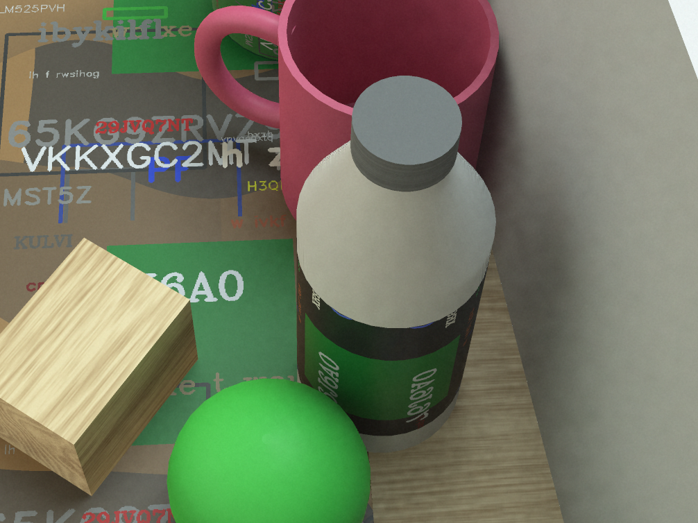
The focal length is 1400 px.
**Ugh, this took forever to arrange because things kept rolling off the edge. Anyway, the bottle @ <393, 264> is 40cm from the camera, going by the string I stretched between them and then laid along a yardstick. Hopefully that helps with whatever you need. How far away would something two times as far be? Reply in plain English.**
That comes to 80cm.

